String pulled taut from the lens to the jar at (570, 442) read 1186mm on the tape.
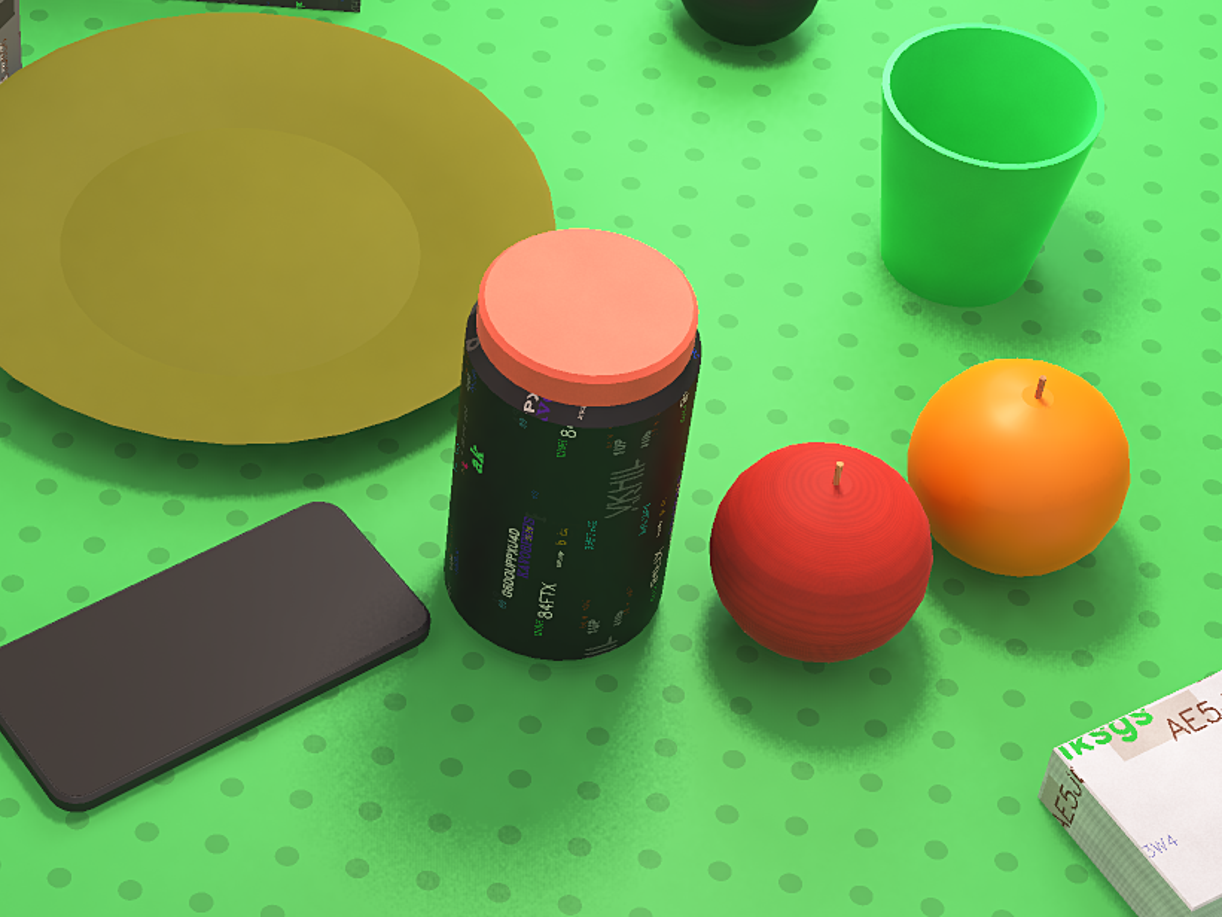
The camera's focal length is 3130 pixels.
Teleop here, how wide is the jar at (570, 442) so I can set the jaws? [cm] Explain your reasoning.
Depth ≈ 118.6 cm, as given
Endpoints: (456, 434), (685, 455)
Span in the image = √((685 − 456)² + (455 − 434)²) = 230 px
Actual span = depth × span in the image / focal length = 118.6 × 230 / 3130 = 8.7 cm
